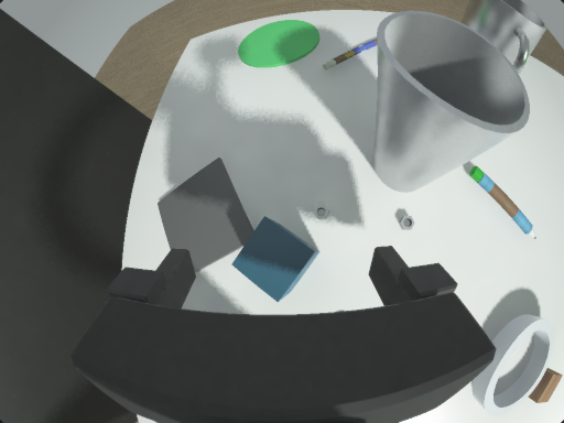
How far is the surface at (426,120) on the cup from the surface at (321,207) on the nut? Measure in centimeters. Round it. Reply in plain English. Measured in 3D, the distance from the surface at (426,120) on the cup to the surface at (321,207) on the nut is 10 centimetres.
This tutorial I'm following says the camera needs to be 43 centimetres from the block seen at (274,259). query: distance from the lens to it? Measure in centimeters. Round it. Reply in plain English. Measured from the camera, the block seen at (274,259) is 12 centimetres away.
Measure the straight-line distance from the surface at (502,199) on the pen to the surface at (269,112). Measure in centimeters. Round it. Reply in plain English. The direct distance between the surface at (502,199) on the pen and the surface at (269,112) works out to 22 centimetres.
